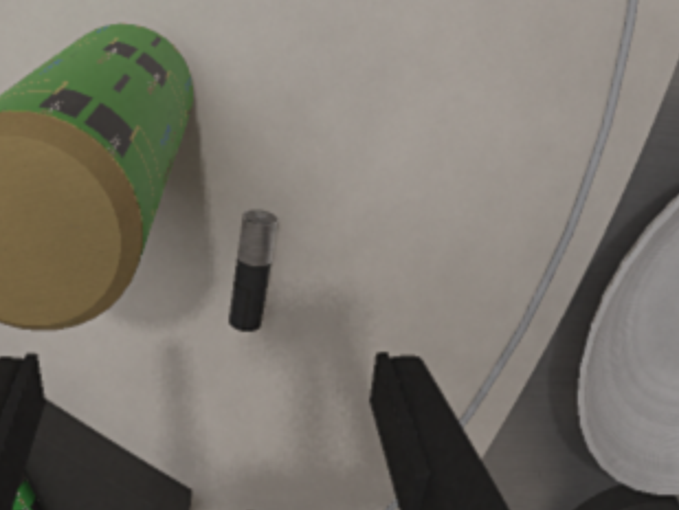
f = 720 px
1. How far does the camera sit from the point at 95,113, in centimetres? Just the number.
14.8
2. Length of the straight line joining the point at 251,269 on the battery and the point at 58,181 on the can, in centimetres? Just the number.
15
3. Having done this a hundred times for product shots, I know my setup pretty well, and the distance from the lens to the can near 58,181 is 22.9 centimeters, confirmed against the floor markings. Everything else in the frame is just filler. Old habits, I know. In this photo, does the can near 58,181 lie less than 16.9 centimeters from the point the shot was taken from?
no
